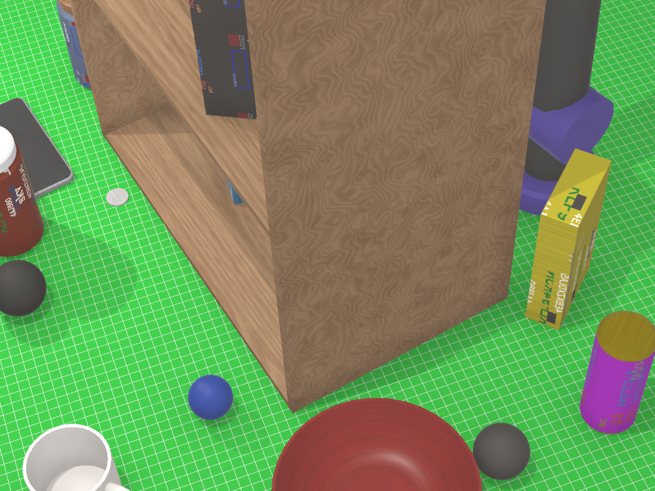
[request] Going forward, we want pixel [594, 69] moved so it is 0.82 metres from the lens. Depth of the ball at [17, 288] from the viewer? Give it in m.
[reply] 1.31 metres
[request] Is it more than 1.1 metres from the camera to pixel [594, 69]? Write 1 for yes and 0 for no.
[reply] 1
